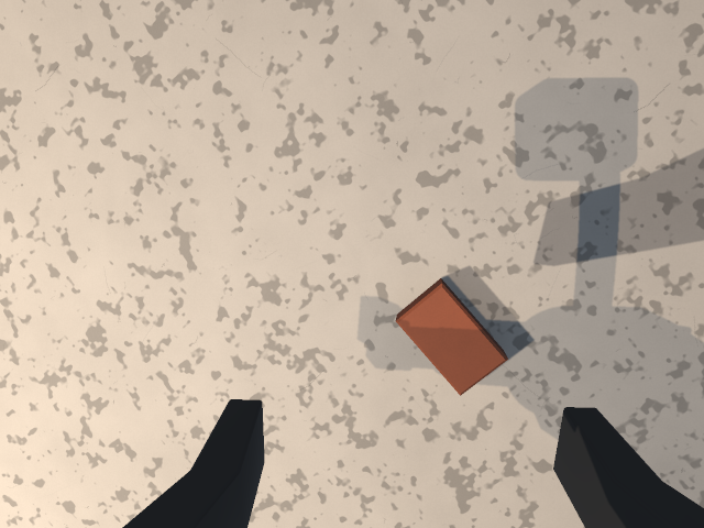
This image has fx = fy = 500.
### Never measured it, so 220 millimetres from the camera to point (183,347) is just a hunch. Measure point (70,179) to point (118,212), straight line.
31 millimetres

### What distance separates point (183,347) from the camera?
266 millimetres

